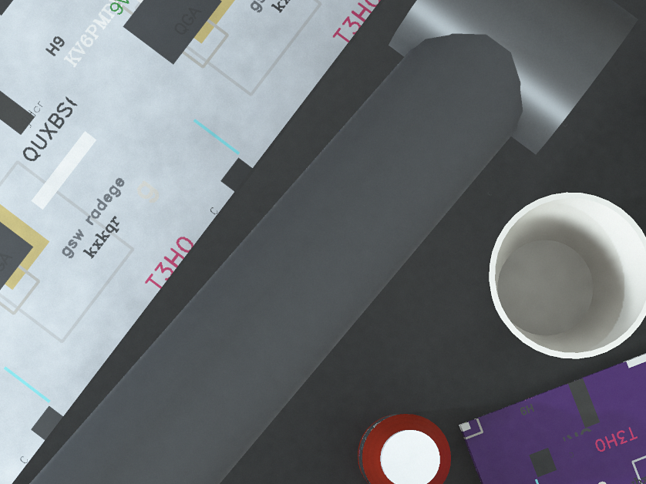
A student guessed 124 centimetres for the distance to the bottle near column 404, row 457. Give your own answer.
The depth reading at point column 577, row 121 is 119 centimetres.
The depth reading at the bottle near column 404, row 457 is 108 centimetres.
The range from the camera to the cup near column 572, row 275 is 118 centimetres.
